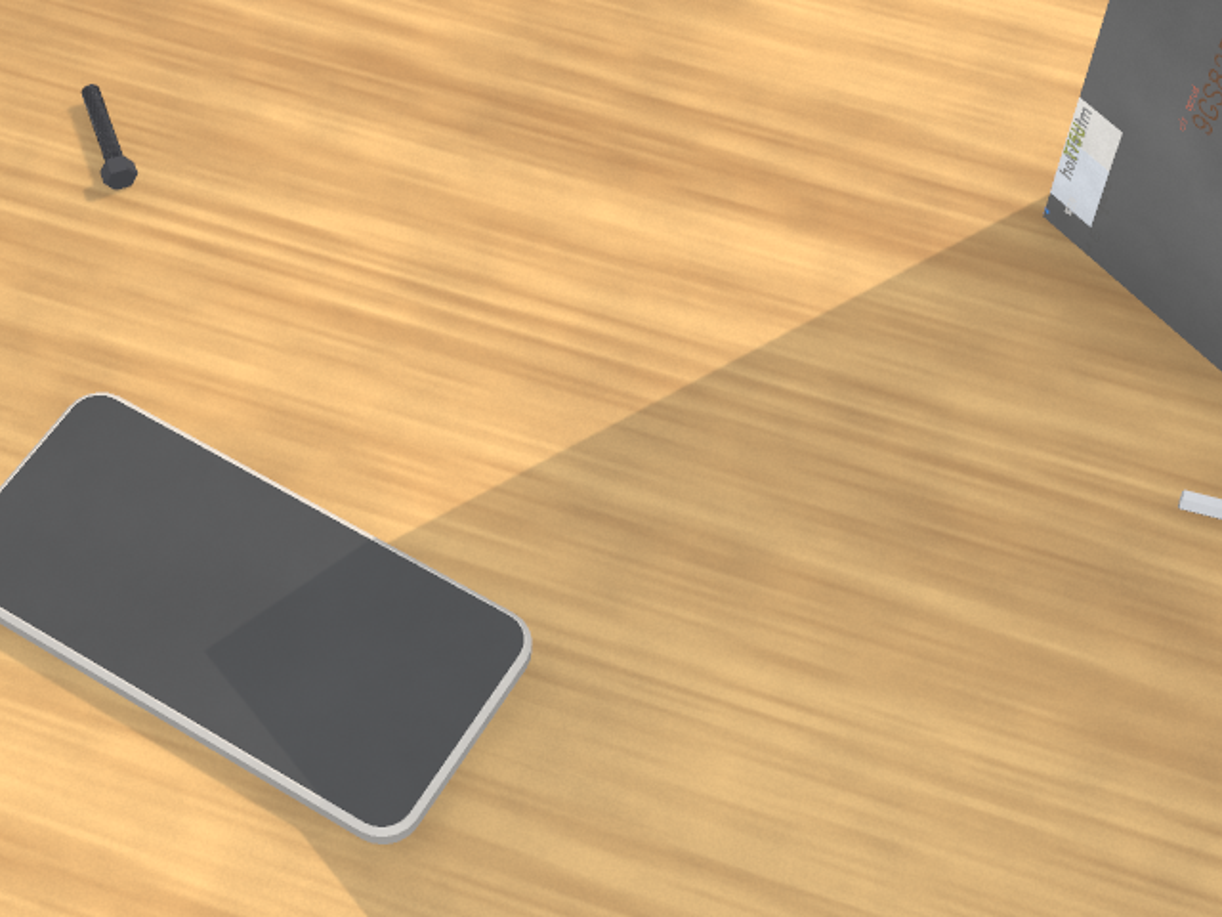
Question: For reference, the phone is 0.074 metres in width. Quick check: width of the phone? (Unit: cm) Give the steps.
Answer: Real size = 7.4 cm (as stated)
No estimate is needed, so the answer is 7.4 cm.
